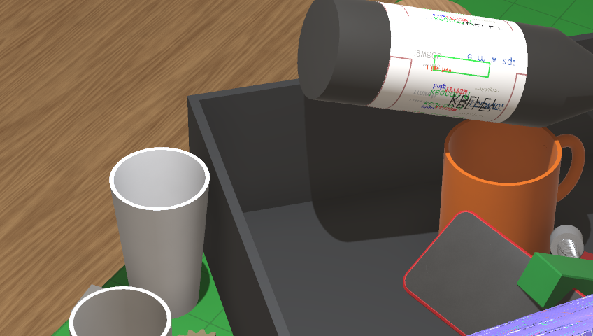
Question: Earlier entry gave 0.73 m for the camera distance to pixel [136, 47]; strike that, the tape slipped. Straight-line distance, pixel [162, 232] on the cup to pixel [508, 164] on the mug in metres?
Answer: 0.3 m

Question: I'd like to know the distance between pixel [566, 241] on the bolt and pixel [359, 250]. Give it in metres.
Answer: 0.16 m

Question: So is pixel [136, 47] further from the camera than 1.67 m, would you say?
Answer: yes

